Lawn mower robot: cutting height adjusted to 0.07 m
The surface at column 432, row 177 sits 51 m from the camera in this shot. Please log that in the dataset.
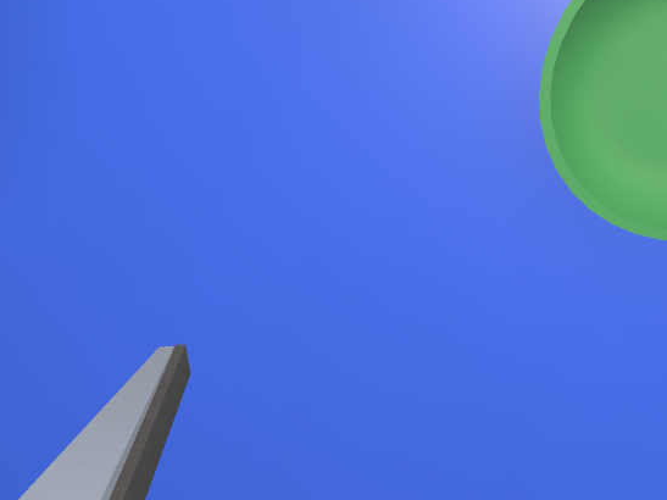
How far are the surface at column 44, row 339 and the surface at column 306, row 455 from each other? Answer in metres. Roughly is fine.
0.11 m
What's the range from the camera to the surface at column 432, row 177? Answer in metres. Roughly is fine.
It looks closer to 0.18 m, so I'd double-check that 51 m.
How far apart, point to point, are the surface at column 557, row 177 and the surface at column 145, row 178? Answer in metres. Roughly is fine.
0.14 m
